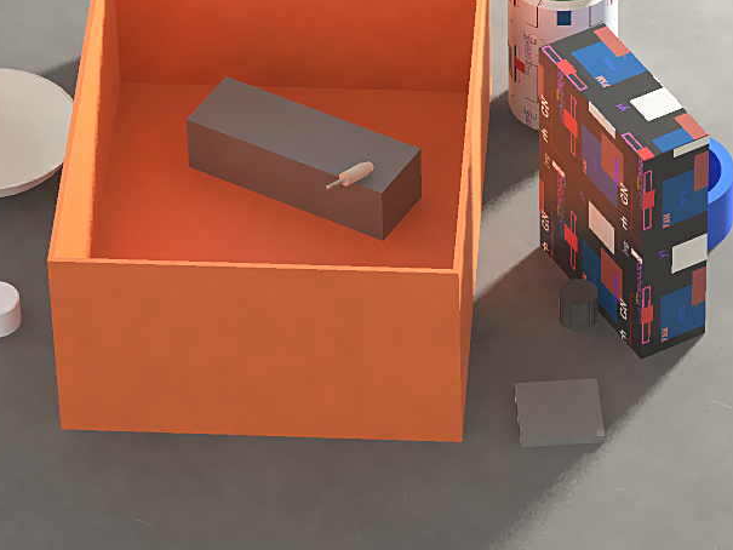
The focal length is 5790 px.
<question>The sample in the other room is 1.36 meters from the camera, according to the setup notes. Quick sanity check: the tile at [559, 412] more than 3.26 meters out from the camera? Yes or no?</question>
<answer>yes</answer>
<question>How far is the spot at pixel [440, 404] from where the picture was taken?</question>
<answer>Roughly 4.29 meters from the viewpoint.</answer>
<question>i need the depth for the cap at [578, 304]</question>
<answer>Close to 4.38 meters.</answer>
